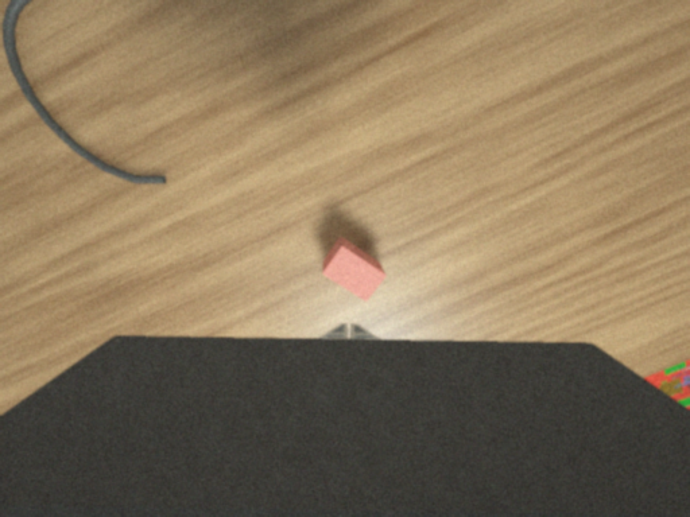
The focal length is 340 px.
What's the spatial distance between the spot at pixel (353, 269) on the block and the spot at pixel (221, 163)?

Approx. 11.7 centimeters.

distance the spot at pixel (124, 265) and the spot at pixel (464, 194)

Approx. 25.7 centimeters.

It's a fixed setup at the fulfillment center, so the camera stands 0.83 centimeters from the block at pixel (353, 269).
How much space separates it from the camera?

0.83 centimeters can't be right. It looks like about 22.8 centimeters.

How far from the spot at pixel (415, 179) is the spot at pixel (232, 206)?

Approx. 13.3 centimeters.

